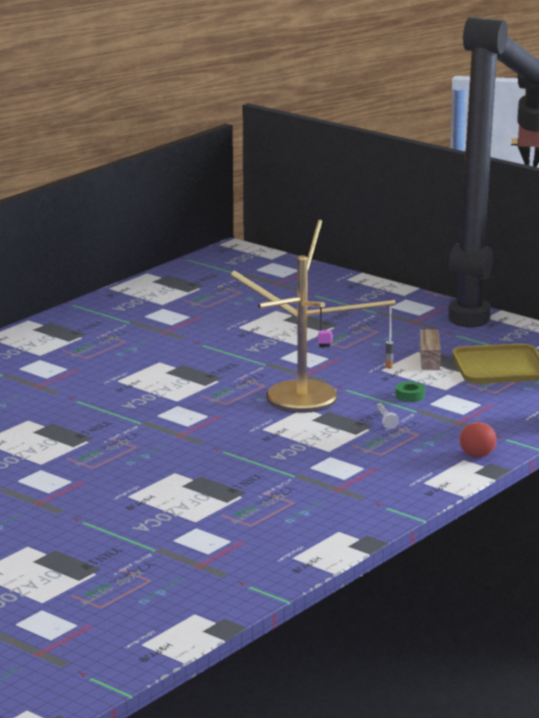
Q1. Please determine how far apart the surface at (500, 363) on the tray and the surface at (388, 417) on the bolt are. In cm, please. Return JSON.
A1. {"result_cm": 38}

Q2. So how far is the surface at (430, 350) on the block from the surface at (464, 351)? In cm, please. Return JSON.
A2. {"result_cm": 12}

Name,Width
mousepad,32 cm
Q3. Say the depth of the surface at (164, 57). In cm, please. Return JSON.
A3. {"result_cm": 648}

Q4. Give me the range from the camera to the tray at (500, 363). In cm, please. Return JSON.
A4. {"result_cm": 428}

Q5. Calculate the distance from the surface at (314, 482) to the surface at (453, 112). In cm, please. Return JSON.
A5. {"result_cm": 206}

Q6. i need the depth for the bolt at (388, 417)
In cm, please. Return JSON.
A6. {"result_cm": 400}

